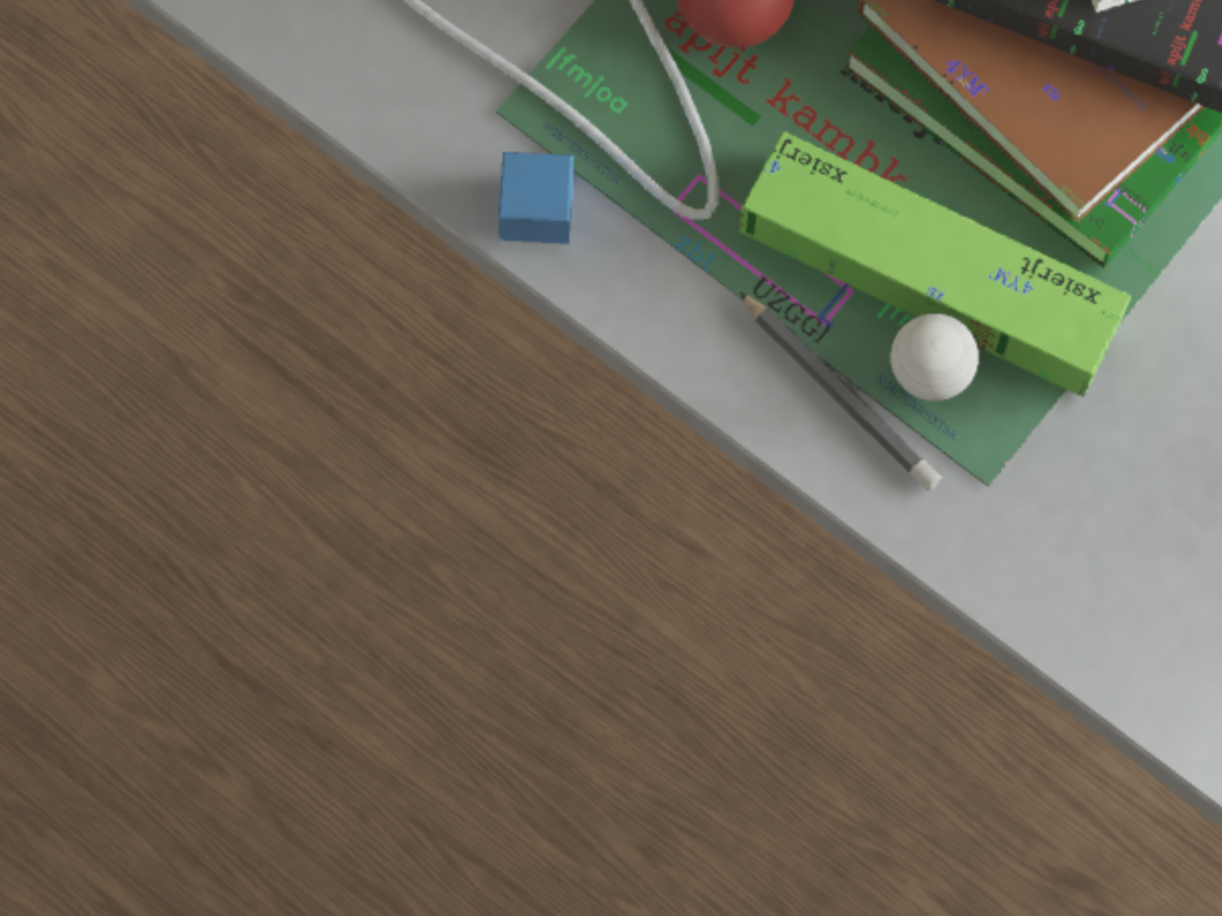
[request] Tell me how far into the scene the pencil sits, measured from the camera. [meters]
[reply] 1.95
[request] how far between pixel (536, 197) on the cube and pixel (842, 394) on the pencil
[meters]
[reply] 0.18
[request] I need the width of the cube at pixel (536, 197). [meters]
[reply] 0.03
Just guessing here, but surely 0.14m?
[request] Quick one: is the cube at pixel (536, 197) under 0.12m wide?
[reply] yep
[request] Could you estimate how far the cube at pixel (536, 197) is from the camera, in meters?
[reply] 1.96
